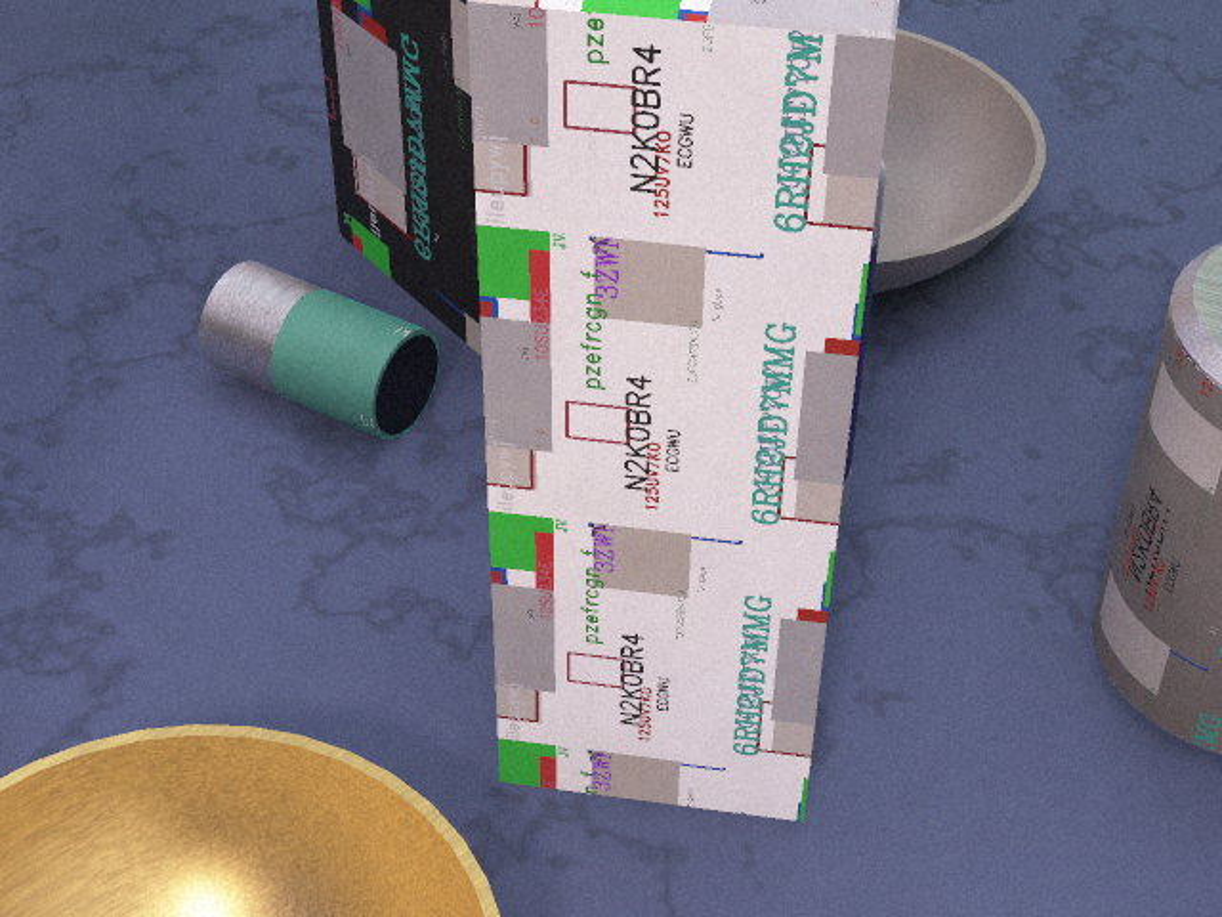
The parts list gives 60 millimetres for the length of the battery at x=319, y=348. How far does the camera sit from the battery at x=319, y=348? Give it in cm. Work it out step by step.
Real span ≈ 6.0 cm (from the question)
Endpoints: (205, 304), (430, 394)
Apparent span = sqrt((430 - 205)^2 + (394 - 304)^2) = 242 px
Focal length ≈ 2010 px
Depth = focal length * real span / apparent span = 2010 * 6.0 / 242 = 49.8 cm
